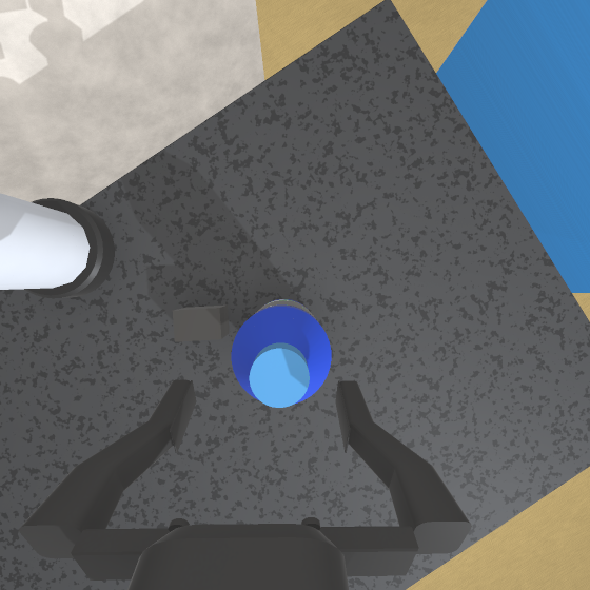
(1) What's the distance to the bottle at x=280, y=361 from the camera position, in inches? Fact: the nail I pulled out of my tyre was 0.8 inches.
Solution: 5.4 inches.
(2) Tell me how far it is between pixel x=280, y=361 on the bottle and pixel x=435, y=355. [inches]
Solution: 8.1 inches.
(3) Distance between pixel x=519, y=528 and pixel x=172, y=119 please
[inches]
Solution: 69.8 inches.
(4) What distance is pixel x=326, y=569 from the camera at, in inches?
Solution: 2.4 inches.
